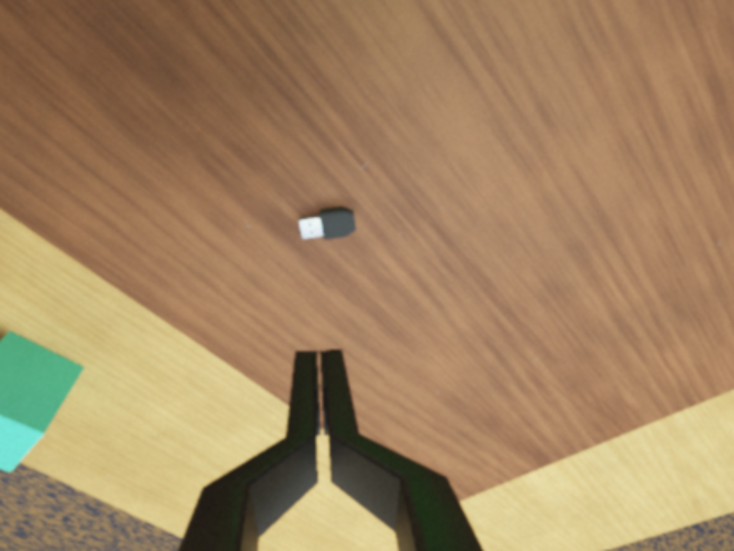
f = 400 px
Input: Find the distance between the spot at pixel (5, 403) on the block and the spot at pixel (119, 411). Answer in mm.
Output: 92 mm
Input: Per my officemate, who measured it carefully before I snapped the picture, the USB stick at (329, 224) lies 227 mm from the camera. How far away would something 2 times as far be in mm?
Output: 454 mm
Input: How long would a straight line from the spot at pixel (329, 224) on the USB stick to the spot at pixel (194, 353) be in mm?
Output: 147 mm
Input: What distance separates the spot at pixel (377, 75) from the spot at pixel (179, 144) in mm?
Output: 108 mm
